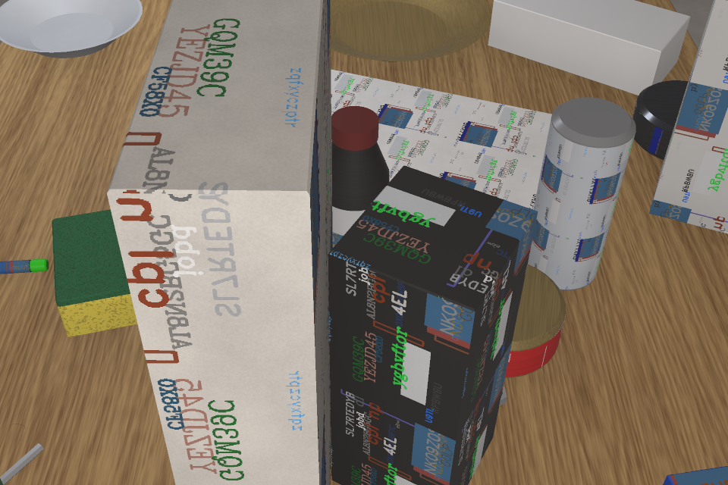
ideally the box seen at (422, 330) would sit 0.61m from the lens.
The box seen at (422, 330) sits 0.39m from the camera.
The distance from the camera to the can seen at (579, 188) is 0.56m.
